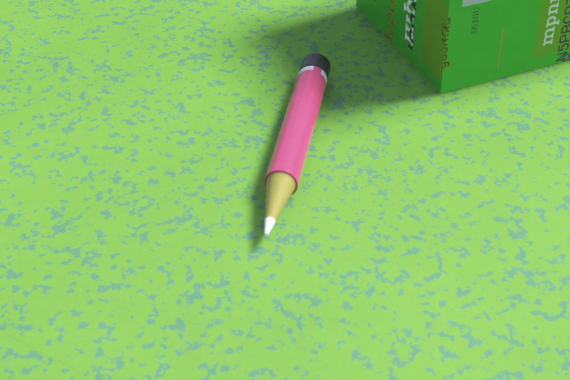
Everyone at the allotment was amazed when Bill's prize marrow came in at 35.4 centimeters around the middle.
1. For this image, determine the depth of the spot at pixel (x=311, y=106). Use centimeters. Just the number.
38.1
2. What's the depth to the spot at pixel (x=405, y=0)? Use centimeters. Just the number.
41
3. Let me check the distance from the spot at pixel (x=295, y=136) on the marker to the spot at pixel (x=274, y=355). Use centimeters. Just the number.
9.1
